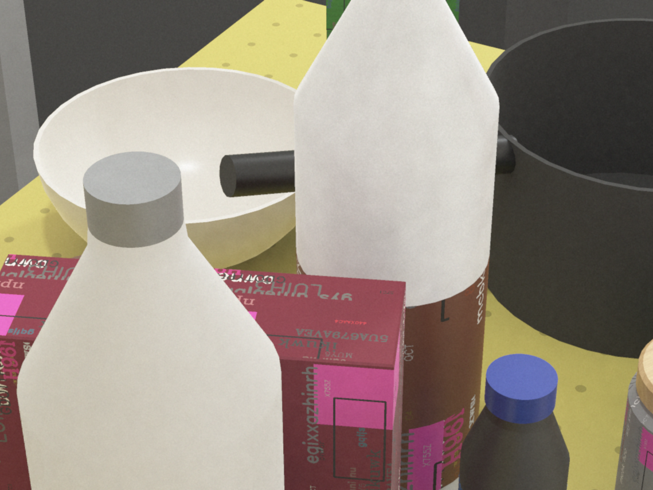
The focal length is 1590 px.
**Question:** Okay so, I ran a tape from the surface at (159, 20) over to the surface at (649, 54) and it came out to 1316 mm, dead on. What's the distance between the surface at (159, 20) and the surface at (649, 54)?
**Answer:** 1316 mm

